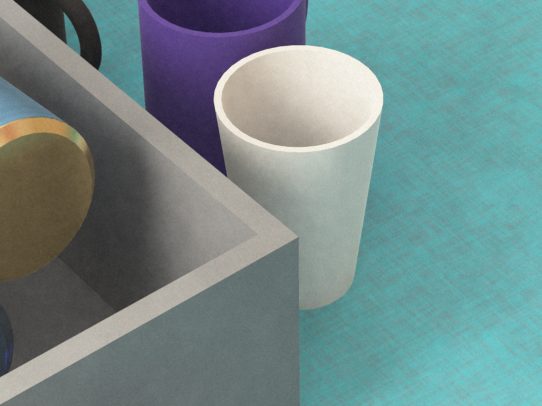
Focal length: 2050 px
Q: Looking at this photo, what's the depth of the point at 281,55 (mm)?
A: 852 mm
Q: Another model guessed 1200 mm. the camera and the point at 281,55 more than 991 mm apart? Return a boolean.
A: false
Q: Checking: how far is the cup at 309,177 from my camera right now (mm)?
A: 814 mm
